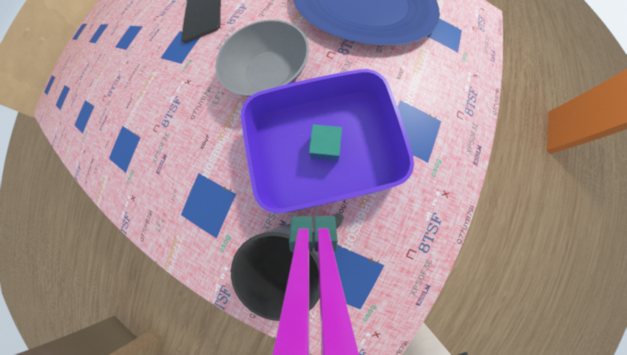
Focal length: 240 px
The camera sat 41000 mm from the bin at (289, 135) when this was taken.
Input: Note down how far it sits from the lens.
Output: 41000 mm can't be right. It looks like about 279 mm.
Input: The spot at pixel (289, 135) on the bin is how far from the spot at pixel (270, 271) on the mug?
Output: 163 mm.
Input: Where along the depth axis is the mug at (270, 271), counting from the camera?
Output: 258 mm.
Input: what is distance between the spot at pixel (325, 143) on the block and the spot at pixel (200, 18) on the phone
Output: 326 mm.
